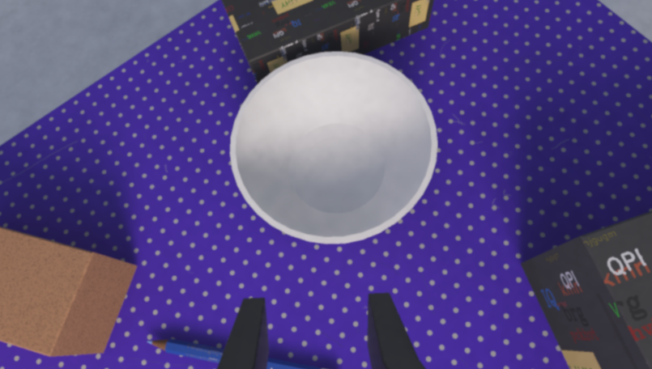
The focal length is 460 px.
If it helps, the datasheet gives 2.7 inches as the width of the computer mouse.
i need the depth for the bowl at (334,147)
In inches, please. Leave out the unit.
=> 11.7
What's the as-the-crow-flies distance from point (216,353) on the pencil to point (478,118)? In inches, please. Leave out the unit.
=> 8.6
